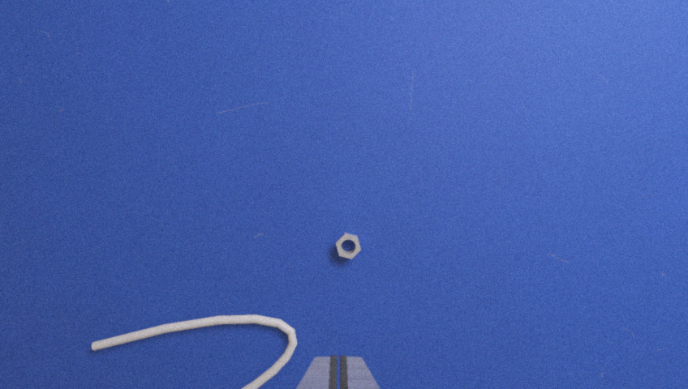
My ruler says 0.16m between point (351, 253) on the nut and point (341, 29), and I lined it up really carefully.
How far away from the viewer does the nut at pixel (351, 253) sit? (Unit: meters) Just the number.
0.271

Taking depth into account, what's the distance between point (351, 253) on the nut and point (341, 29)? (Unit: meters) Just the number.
0.16

